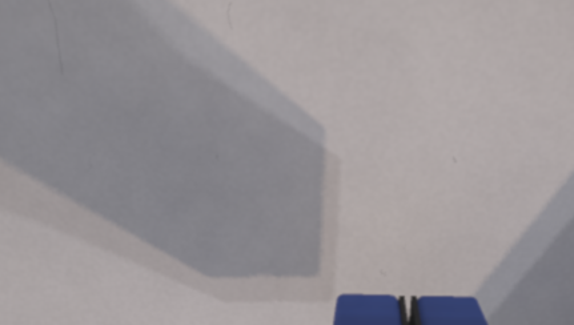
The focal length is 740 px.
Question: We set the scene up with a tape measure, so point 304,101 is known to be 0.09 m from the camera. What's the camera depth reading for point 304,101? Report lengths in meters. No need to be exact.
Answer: It's 0.09 m, as stated.

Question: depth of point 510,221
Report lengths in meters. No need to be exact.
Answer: 0.1 m.

